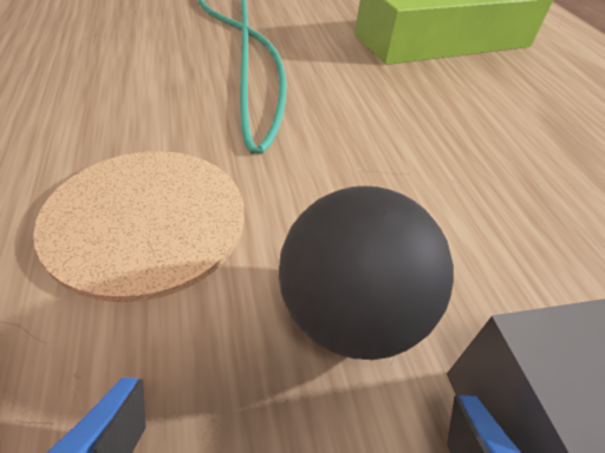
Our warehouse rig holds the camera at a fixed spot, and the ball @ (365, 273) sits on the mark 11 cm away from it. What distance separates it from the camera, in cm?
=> 11
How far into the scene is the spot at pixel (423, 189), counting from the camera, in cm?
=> 21
